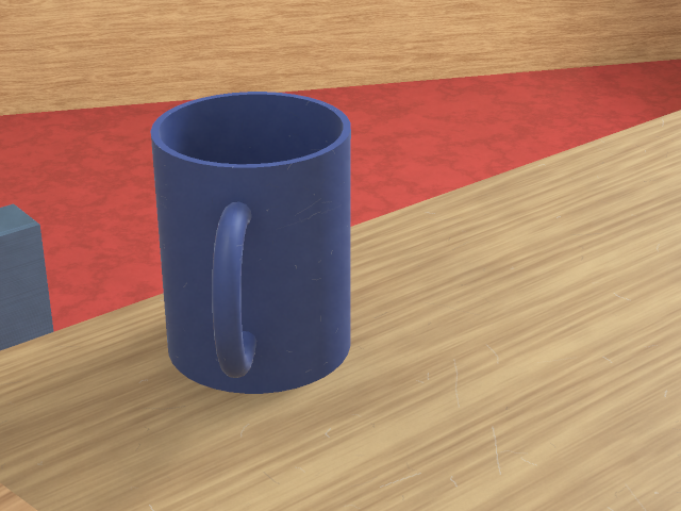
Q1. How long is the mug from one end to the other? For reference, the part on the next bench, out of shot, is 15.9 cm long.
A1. 12.2 cm, roughly.

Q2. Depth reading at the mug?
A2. Depth: 46 cm.

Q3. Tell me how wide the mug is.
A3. It's about 7.4 cm across.

